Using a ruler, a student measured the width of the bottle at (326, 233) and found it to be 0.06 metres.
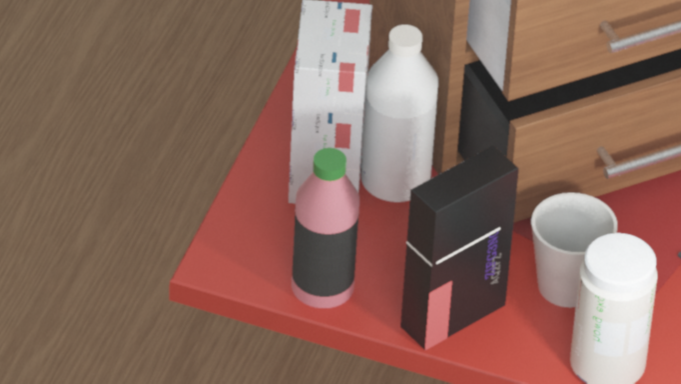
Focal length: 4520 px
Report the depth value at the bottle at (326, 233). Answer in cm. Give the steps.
Real span = 6.0 cm (from the question)
Opposite edges: (295, 226), (357, 229)
Span in pixels = sqrt((357 - 295)^2 + (229 - 226)^2) = 62 px
Depth = focal length * real span / span in pixels = 4520 * 6.0 / 62 = 437.4 cm
